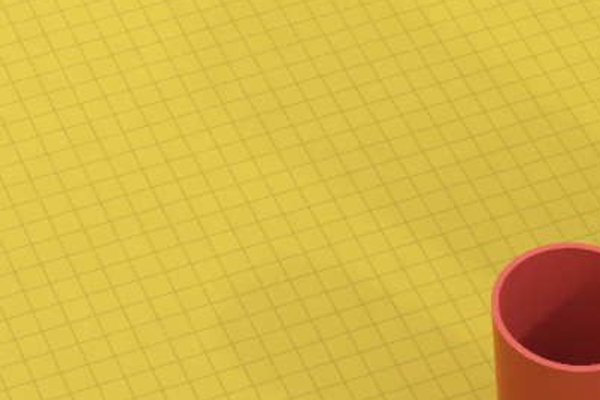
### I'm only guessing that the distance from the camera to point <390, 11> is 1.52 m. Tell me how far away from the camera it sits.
1.53 m.

